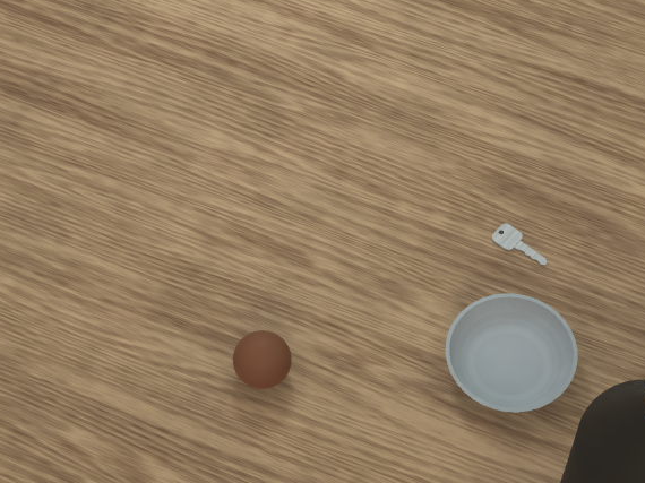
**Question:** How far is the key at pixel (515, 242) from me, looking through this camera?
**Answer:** 1.259 meters

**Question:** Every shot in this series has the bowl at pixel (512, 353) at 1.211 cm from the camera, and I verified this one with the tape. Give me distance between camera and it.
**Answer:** It looks closer to 1.211 meters, so I'd double-check that 1.211 cm.

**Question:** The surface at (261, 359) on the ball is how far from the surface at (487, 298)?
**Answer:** 0.176 meters

